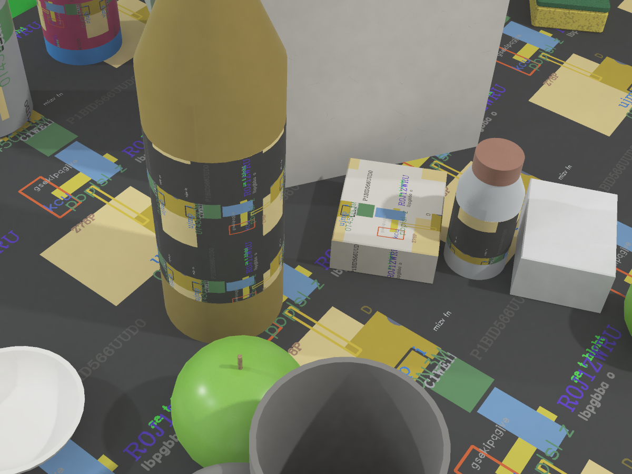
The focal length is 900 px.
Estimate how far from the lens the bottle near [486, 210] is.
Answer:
555 mm
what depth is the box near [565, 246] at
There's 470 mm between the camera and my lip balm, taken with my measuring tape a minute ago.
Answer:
574 mm
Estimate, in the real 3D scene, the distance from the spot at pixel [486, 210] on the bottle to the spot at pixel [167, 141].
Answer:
212 mm
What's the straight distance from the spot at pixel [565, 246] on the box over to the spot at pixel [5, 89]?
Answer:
406 mm
